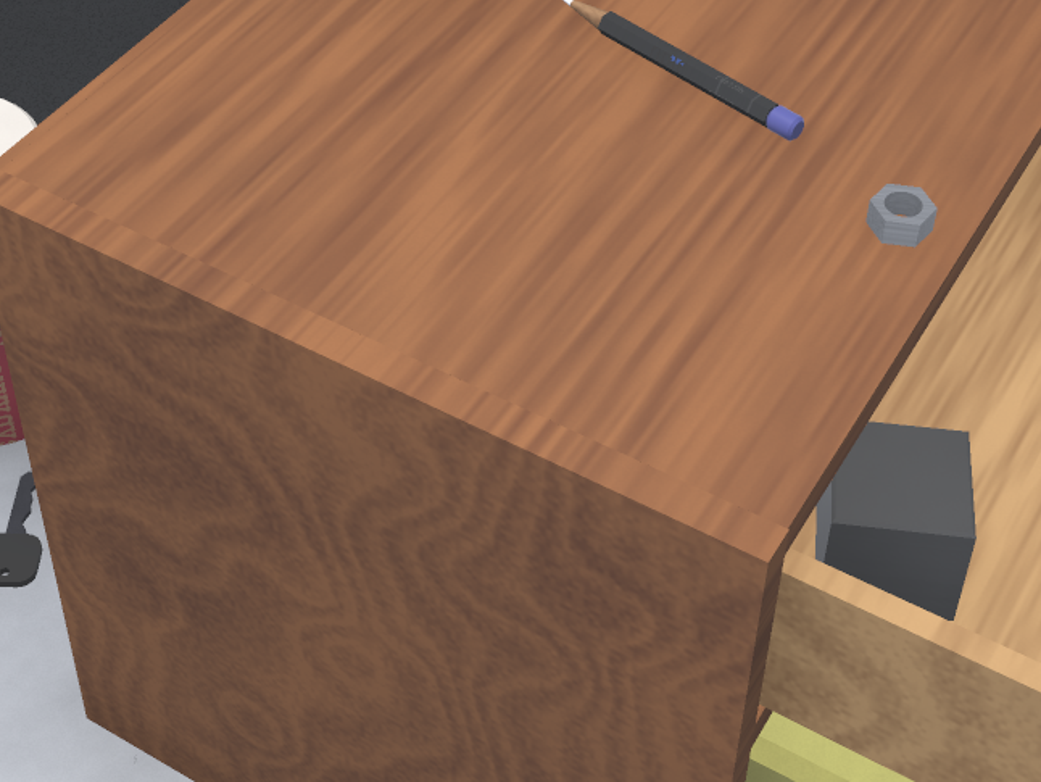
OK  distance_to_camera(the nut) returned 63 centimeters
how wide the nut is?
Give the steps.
Distance: about 63.0 cm (your figure)
Opposite edges: (869, 210), (934, 220)
Size in pixels = sqrt((934 - 869)^2 + (220 - 210)^2) = 66 px
Focal length: about 1980 px
True size = distance * size in pixels / focal length = 63.0 * 66 / 1980 = 2.1 cm
